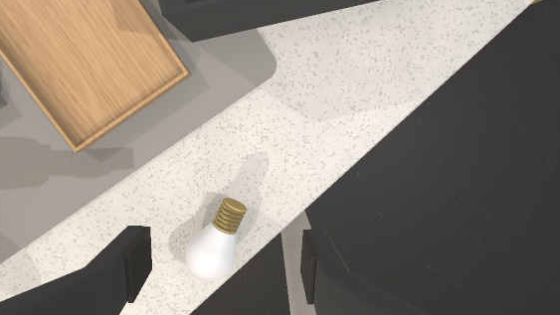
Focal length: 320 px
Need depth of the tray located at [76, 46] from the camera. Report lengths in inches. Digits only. 11.7
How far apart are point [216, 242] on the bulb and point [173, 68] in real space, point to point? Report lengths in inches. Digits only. 6.7
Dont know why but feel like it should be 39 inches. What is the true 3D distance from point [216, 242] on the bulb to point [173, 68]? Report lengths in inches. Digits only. 6.7
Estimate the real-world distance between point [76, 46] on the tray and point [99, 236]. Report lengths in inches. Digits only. 7.6
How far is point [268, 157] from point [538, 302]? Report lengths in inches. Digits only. 66.2
